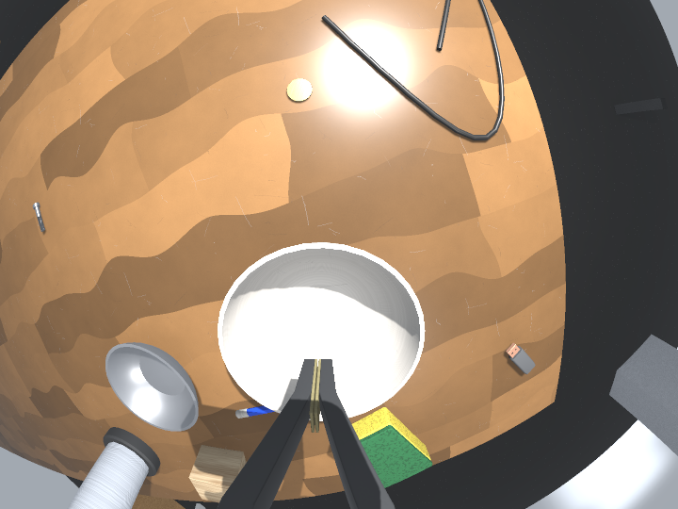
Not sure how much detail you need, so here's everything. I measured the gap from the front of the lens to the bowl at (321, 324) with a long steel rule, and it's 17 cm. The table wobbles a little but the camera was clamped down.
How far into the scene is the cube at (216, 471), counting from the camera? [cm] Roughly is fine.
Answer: The camera is 17 cm from the cube at (216, 471).
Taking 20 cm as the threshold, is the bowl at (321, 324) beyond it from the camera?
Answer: Nope.
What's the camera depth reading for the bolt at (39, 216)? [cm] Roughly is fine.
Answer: 13 cm.
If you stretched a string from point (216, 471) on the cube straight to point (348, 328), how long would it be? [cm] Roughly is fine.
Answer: It comes to 18 cm.
